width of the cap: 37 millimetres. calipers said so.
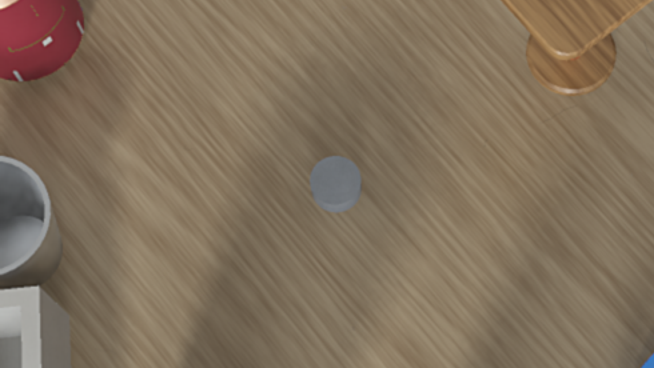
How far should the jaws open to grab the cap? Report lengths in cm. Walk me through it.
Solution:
Physical size = 3.7 cm (your figure)
So the width is 3.7 cm.
